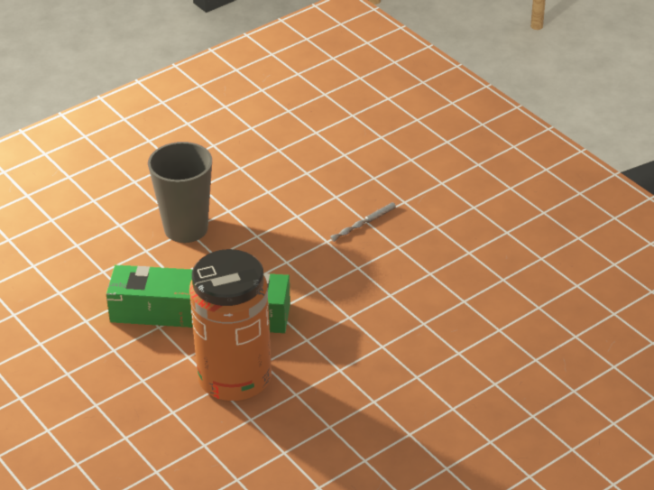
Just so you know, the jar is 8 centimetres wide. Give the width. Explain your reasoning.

Physical size = 8.0 cm (given)
There's nothing to calculate: the width is 8.0 cm.
